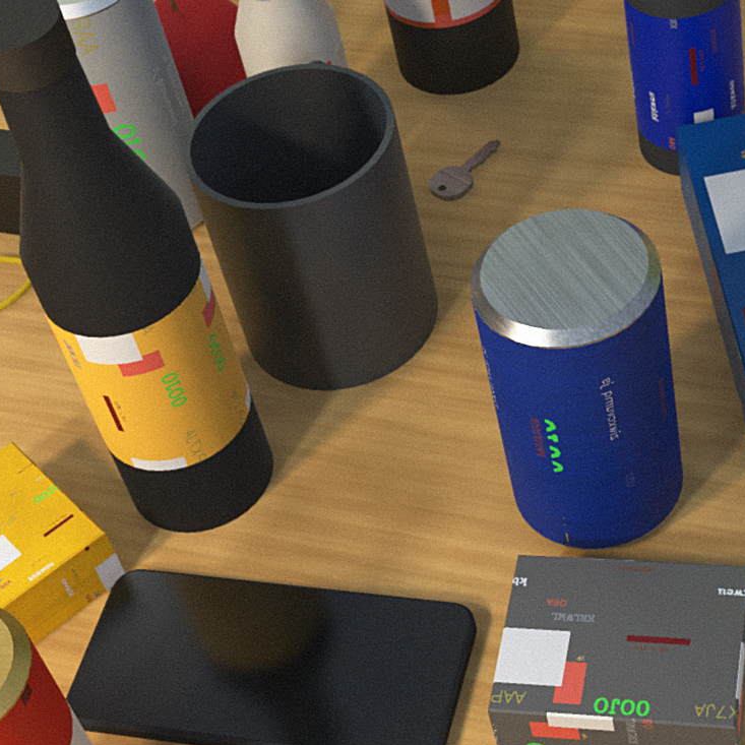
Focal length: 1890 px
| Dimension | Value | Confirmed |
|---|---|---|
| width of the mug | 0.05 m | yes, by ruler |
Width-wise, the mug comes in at 0.05 m.
